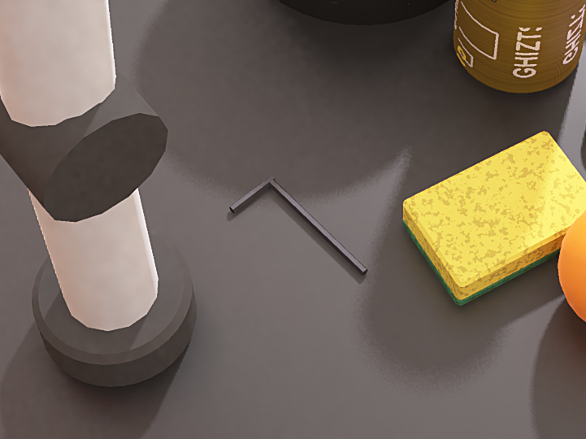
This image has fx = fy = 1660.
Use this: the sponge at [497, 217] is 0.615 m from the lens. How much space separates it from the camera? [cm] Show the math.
Depth ≈ 61.5 cm (from the question)
Answer: 61.5 cm
